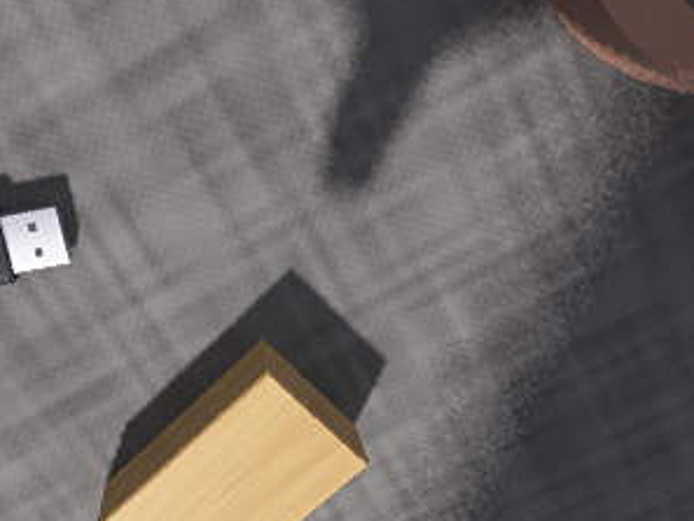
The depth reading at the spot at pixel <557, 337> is 20 cm.
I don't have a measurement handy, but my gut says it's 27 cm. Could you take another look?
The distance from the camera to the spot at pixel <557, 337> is 20 cm.
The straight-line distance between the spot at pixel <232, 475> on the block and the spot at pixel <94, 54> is 9 cm.
